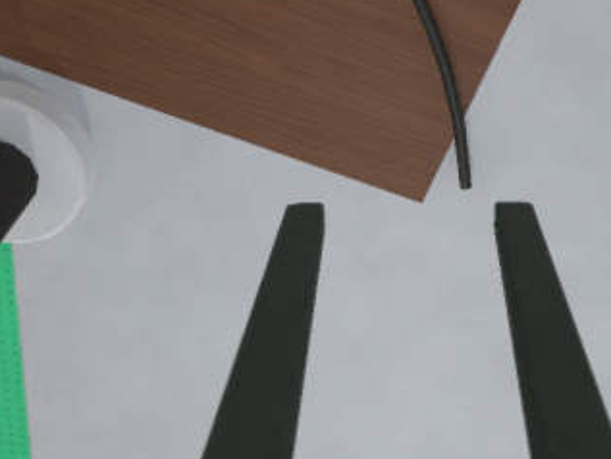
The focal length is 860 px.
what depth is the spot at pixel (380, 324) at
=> 53 cm
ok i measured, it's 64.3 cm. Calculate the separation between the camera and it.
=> 64.3 cm
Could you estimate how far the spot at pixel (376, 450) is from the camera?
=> 71.4 cm
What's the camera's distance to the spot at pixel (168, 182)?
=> 59.3 cm
